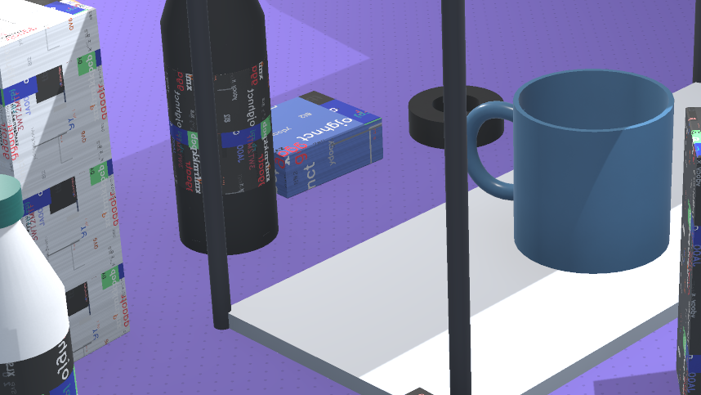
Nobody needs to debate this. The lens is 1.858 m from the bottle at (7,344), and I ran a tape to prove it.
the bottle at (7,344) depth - 1.858 m
